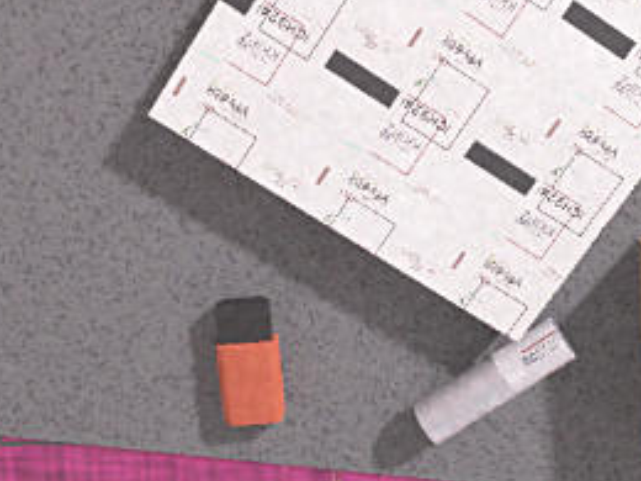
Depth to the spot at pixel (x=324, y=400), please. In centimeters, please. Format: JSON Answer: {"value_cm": 42.3}
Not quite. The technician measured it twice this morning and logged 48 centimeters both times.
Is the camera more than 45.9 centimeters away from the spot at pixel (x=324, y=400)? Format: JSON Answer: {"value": true}
